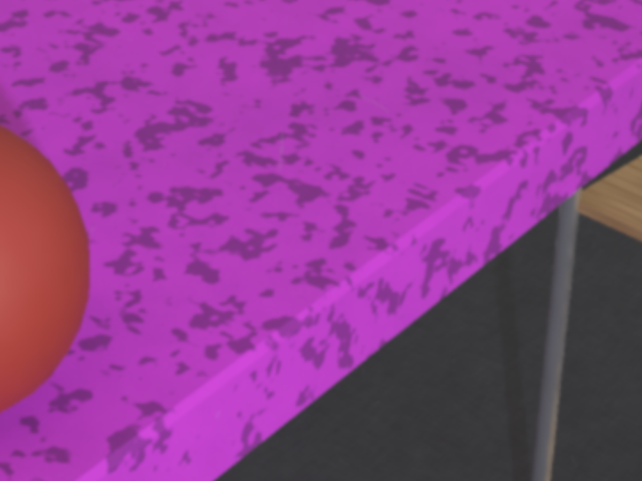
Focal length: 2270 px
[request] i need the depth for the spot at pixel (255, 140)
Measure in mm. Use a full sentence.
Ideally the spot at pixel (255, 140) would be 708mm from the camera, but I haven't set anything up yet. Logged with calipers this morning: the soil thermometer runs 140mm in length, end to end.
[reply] The distance from the camera to the spot at pixel (255, 140) is 627mm.
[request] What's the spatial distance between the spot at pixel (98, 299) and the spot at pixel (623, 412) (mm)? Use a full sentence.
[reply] Measured point to point, the spot at pixel (98, 299) and the spot at pixel (623, 412) are 1264mm apart.
